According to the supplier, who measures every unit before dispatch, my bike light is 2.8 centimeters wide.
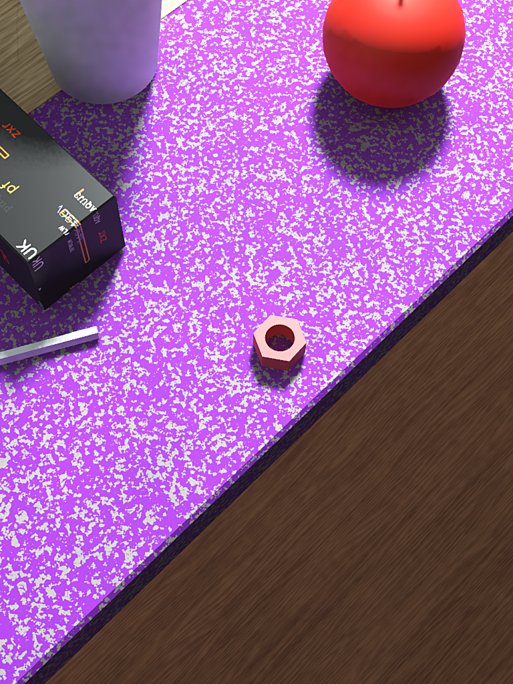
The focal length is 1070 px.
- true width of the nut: 2.2 centimeters
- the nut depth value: 44.6 centimeters
